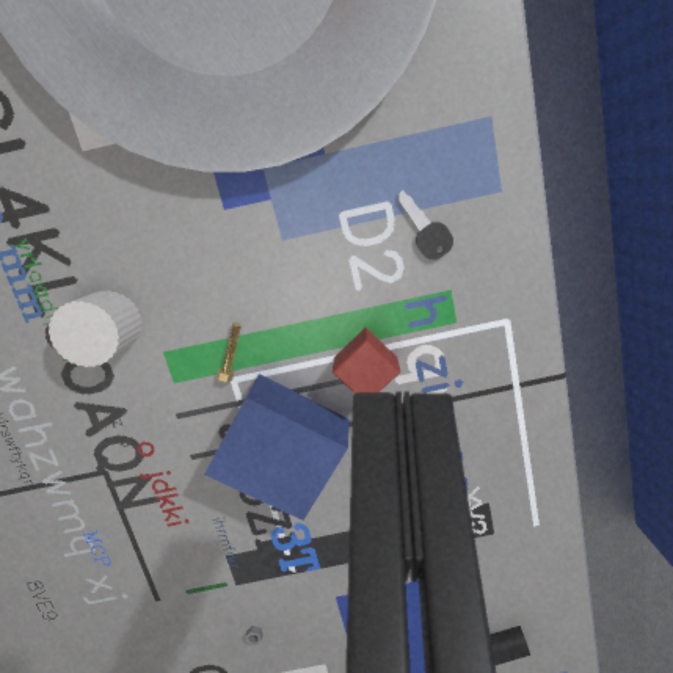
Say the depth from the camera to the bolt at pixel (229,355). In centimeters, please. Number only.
26.7
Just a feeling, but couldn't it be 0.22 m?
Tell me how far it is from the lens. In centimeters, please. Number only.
26.7
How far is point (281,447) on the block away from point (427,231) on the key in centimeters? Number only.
13.5
